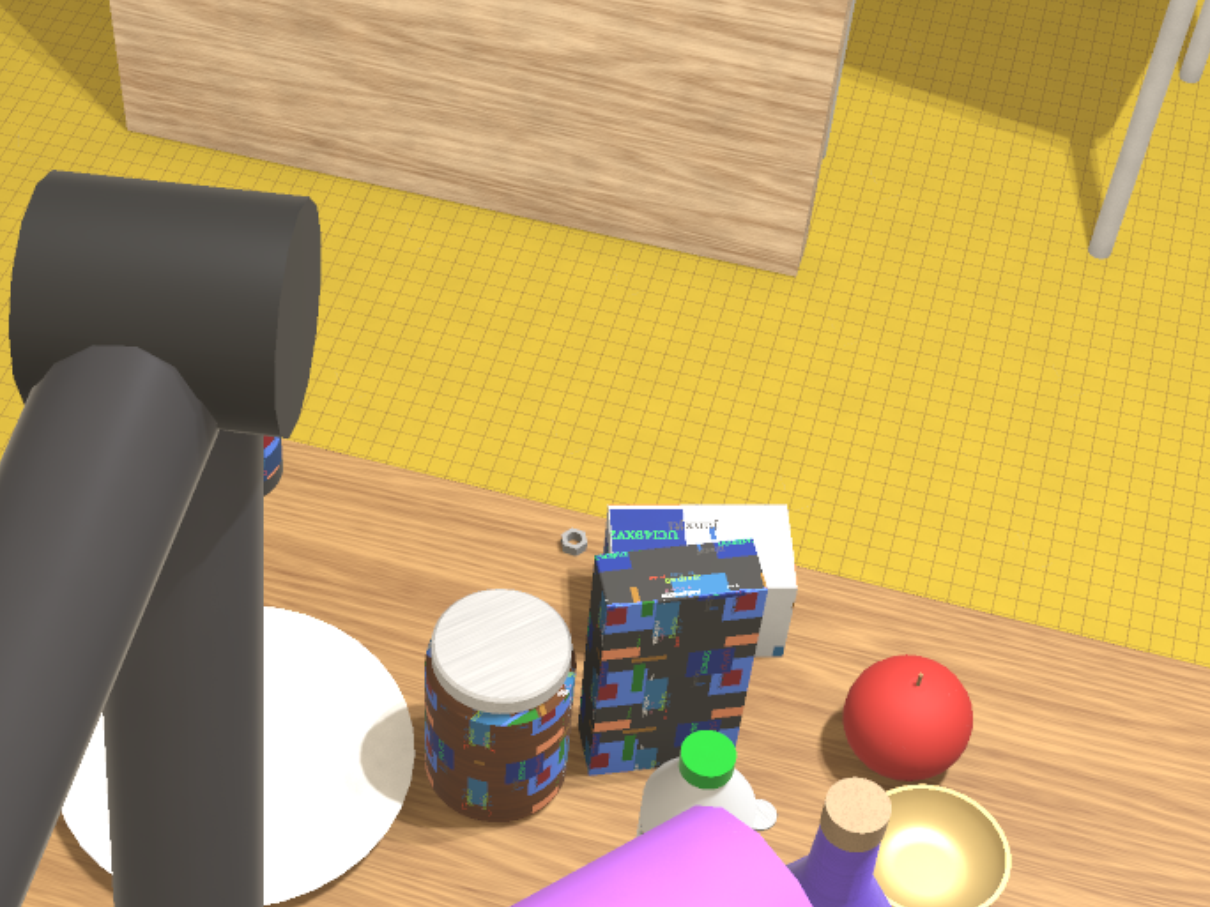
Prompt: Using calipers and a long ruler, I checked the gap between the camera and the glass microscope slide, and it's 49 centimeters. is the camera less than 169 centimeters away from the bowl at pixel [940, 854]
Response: yes

